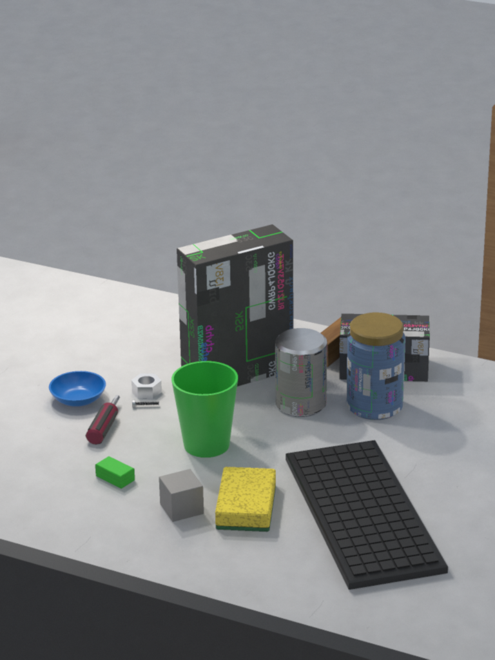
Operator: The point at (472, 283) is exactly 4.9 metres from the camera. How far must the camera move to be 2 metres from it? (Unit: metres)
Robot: 2.9 metres.
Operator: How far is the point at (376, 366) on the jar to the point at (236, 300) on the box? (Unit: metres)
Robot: 0.23 metres.
